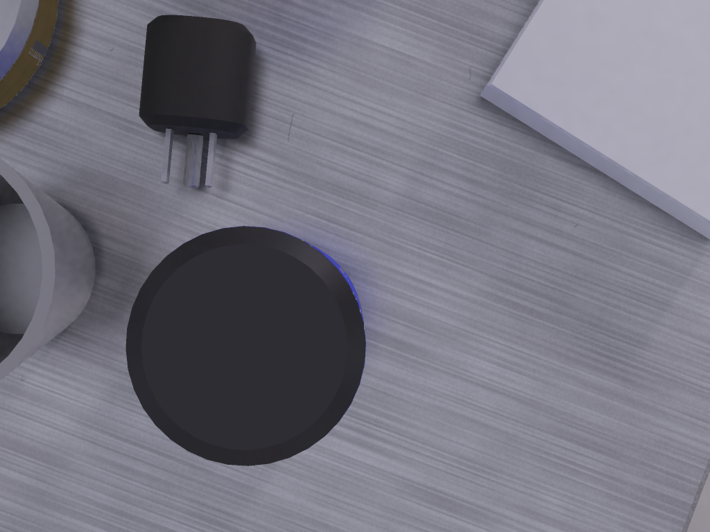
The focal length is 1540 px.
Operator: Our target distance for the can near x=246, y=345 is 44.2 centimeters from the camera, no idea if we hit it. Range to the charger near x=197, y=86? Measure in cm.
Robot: 43.1
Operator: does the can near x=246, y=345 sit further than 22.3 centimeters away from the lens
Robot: Yes
